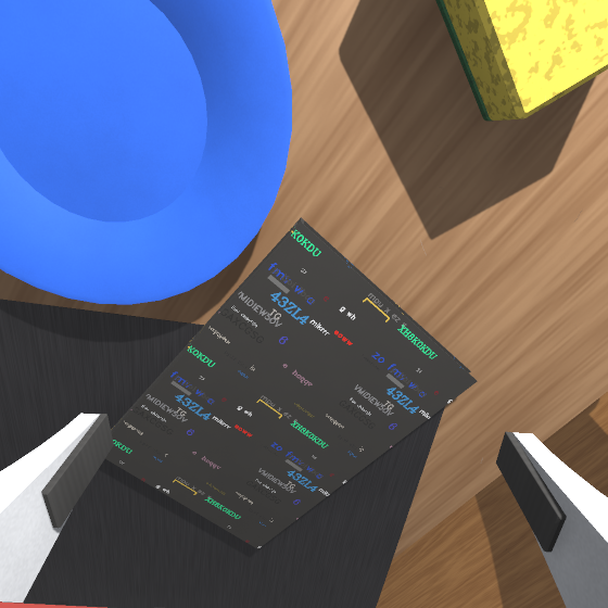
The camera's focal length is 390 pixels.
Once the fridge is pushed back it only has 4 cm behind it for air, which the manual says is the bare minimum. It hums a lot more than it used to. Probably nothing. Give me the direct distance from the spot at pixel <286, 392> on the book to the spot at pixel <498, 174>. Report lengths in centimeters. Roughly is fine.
approx 15 cm
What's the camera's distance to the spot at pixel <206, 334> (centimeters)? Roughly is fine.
21 cm.
